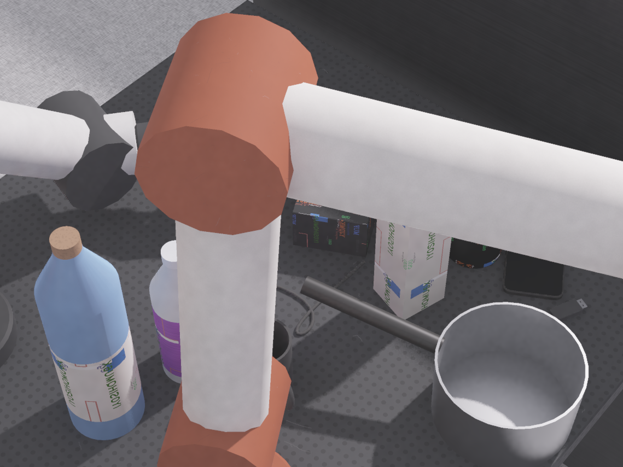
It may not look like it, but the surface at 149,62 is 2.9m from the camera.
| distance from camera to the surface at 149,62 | 2.9m |
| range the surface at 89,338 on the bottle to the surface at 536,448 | 0.51m |
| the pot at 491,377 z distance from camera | 1.46m |
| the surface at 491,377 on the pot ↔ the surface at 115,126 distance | 0.56m |
